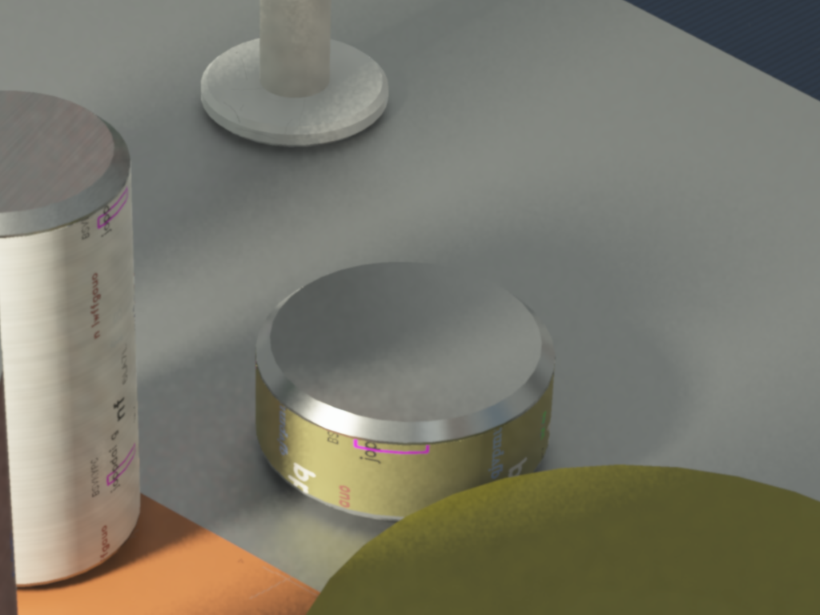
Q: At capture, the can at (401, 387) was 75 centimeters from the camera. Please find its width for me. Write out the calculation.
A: Depth ≈ 75.0 cm (your figure)
Endpoints: (255, 391), (552, 391)
Apparent span = 552 − 255 = 297 px
Focal length ≈ 3060 px
Real span = depth × apparent span / focal length = 75.0 × 297 / 3060 = 7.3 cm
